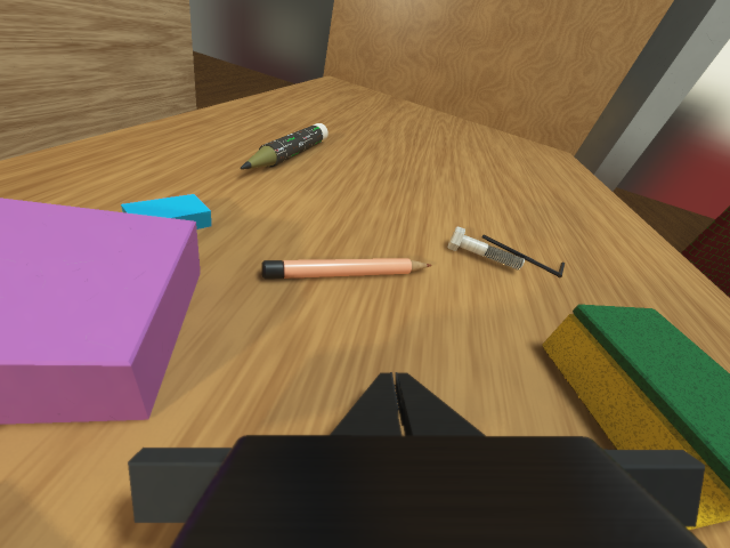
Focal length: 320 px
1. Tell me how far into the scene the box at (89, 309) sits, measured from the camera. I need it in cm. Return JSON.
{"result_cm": 9.8}
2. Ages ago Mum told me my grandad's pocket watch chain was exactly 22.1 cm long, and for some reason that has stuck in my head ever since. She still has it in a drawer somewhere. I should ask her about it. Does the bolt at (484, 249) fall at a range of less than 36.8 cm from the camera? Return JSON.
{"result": true}
